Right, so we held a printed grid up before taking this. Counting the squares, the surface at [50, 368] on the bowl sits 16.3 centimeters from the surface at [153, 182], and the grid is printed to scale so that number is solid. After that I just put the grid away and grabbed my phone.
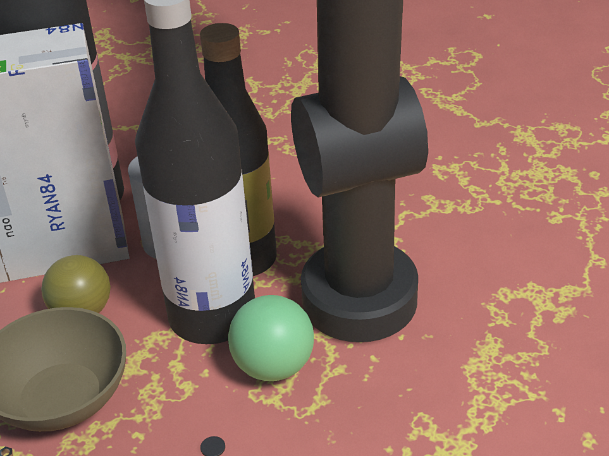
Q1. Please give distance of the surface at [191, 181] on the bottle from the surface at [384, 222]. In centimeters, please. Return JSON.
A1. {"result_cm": 13.1}

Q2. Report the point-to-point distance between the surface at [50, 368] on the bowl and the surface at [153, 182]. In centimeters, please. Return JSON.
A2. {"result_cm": 16.3}

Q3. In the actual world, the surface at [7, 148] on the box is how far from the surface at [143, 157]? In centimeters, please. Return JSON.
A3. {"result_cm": 13}

